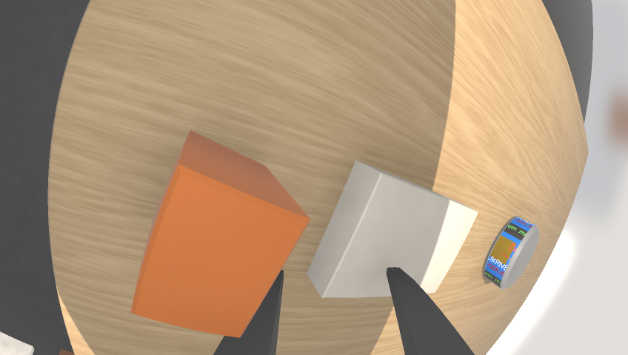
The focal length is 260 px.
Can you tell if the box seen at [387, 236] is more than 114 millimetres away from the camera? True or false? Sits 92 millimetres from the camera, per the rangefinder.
false

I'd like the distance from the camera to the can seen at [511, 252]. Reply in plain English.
156 millimetres.

